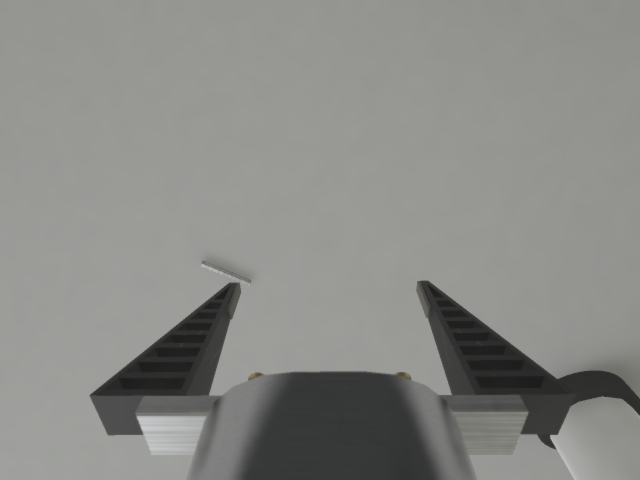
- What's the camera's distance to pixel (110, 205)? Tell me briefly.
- The camera sees pixel (110, 205) at a depth of 244 mm.
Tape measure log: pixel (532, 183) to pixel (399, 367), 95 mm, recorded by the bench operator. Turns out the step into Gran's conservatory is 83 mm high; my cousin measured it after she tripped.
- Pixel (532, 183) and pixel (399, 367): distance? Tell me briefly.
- The 3D distance between pixel (532, 183) and pixel (399, 367) comes to 95 mm.
